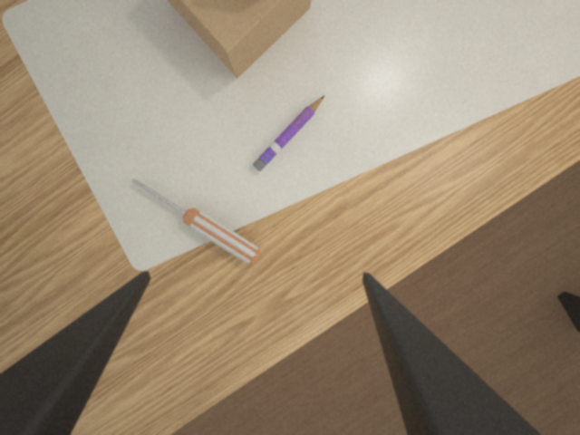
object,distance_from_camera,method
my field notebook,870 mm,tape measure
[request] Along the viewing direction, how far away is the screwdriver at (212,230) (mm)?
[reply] The depth is 231 mm.
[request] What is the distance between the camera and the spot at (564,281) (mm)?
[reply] It's about 1152 mm away.
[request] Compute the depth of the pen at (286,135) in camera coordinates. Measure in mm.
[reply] About 232 mm from the camera.
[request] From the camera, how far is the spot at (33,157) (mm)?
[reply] 236 mm from the camera.
